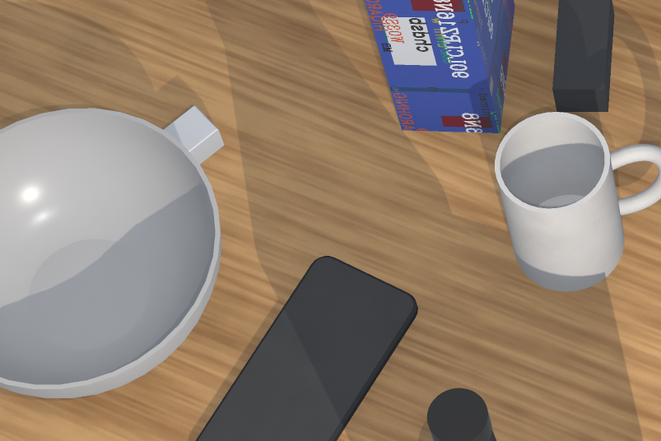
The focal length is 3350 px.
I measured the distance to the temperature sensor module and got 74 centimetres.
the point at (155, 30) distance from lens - 213 centimetres
